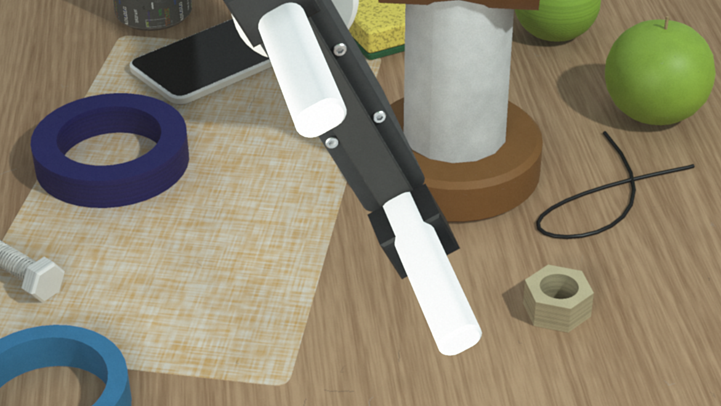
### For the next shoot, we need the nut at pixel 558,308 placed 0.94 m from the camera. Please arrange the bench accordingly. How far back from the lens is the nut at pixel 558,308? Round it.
Roughly 0.9 m.

